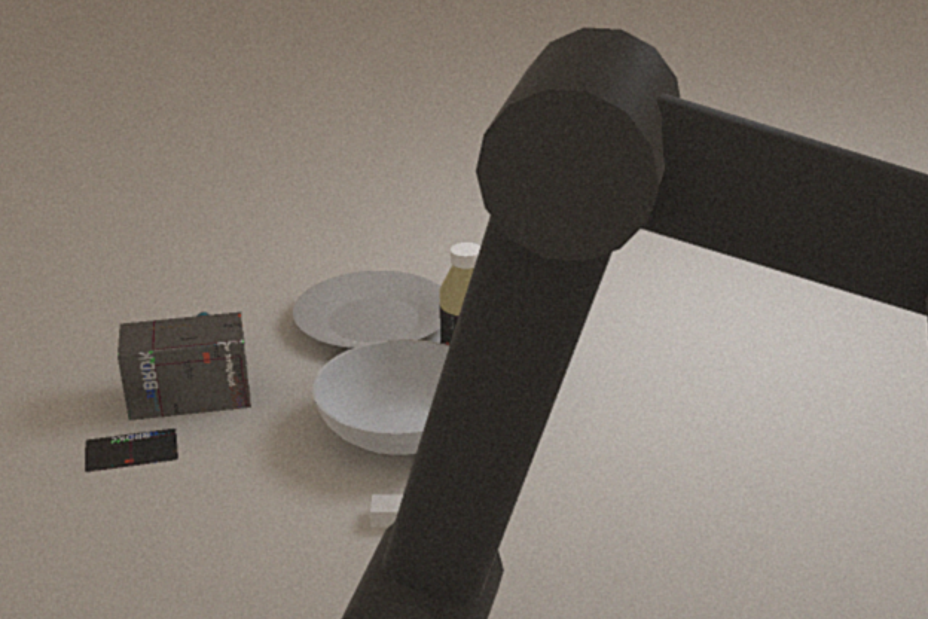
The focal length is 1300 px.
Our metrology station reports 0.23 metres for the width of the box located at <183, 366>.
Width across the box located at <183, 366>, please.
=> 0.23 metres
